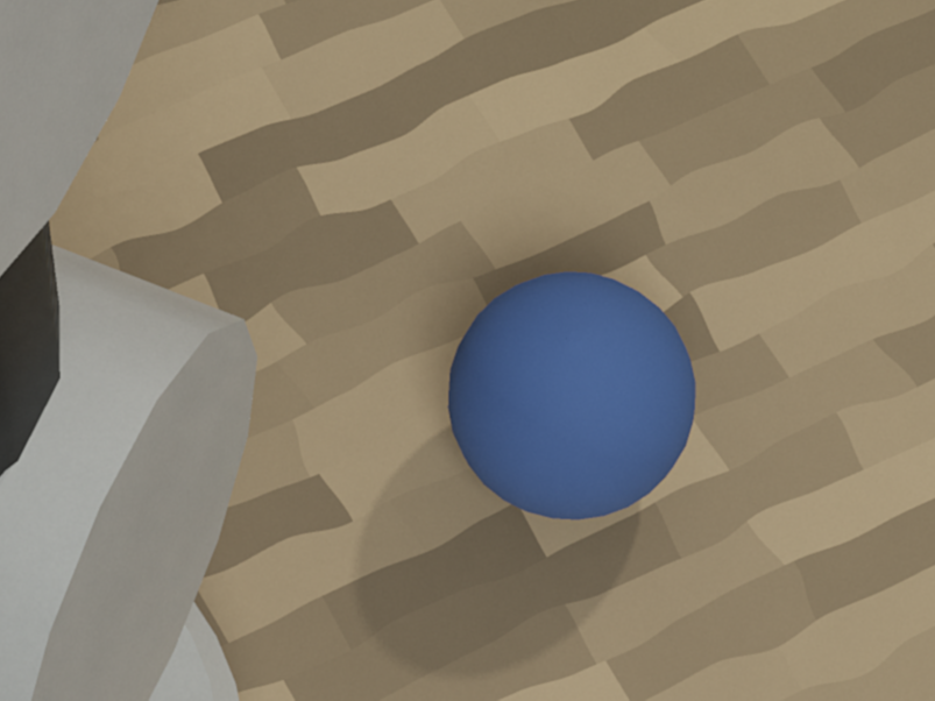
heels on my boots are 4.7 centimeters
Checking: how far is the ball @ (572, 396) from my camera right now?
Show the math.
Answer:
Actual size ~ 3.9 cm
Opposite edges: (448, 388), (694, 402)
Size in the image = sqrt((694 - 448)**2 + (402 - 388)**2) = 246 px
Focal length ~ 4940 px
Depth = focal length * actual size / size in the image = 4940 * 3.9 / 246 = 78.3 cm
